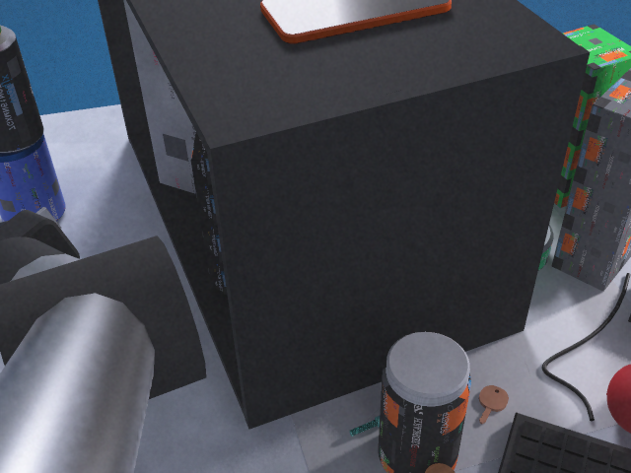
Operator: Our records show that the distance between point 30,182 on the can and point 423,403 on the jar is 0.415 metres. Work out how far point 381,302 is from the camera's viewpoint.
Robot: About 0.532 metres
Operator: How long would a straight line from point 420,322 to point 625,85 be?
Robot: About 0.235 metres
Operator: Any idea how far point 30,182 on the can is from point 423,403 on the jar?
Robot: 0.415 metres
